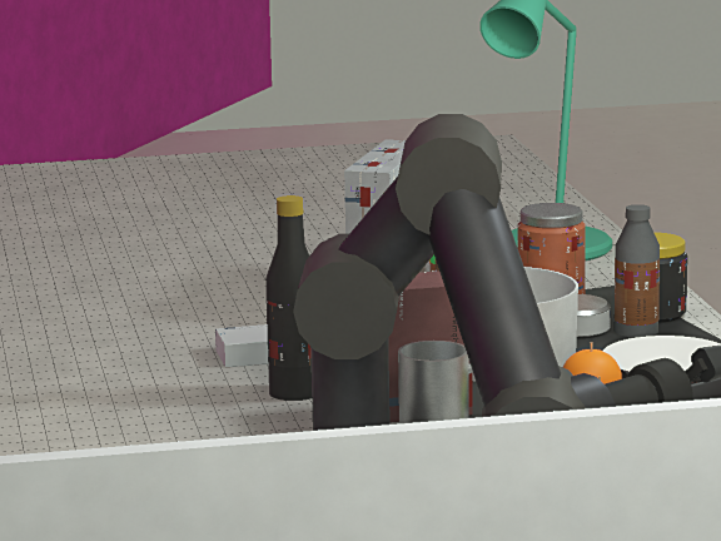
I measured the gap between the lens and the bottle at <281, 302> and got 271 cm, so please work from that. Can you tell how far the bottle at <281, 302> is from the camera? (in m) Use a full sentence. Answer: The bottle at <281, 302> sits 2.71 meters from the camera.
